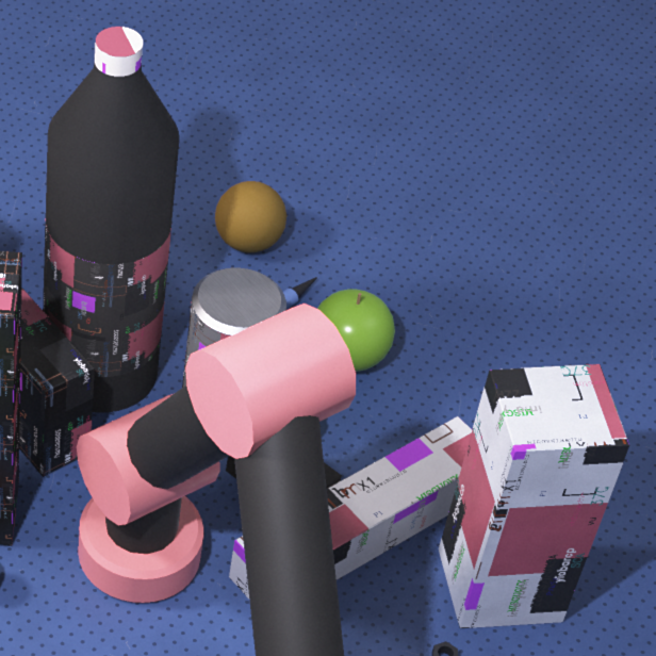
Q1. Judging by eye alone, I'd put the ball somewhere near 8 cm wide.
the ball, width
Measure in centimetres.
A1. 6 cm

